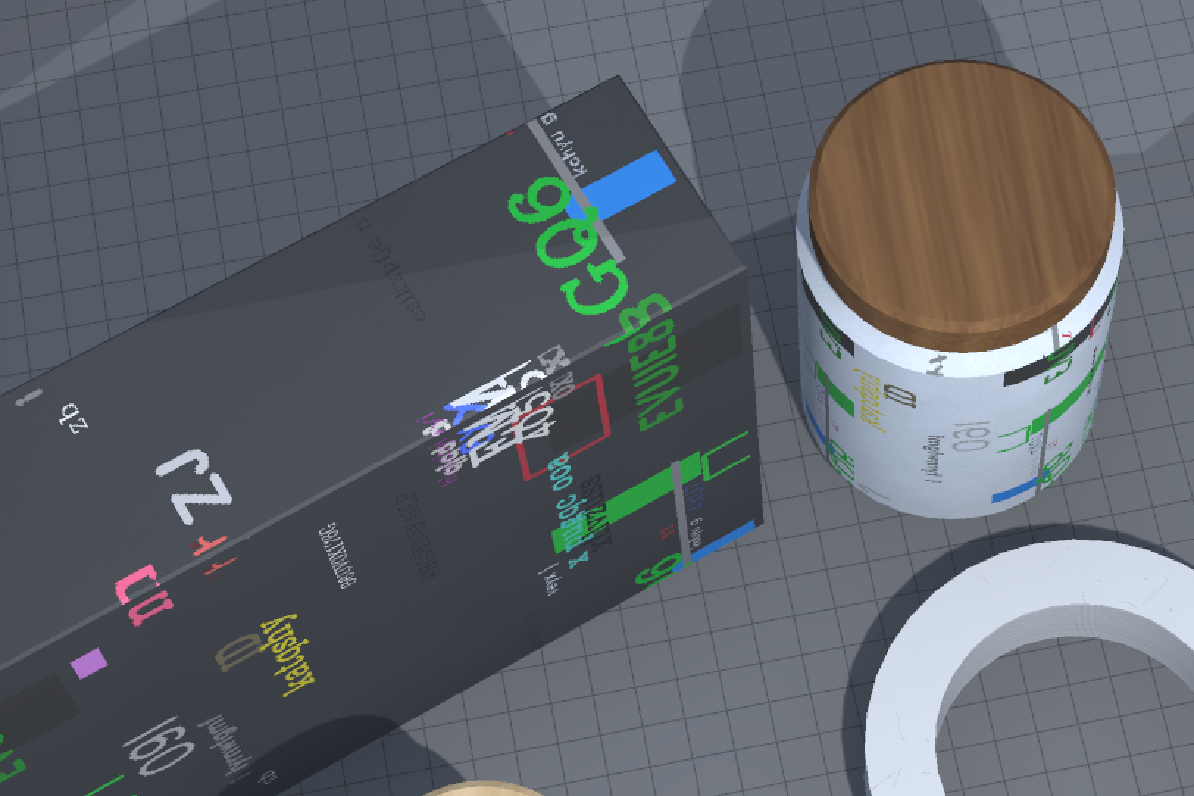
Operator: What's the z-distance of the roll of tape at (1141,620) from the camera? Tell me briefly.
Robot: I'd estimate 0.851 metres.
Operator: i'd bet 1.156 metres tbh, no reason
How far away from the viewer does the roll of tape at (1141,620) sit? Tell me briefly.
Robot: 0.851 metres.
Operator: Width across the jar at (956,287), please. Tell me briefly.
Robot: Roughly 0.078 metres.
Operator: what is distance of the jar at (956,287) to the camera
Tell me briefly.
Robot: Looks like 0.782 metres.
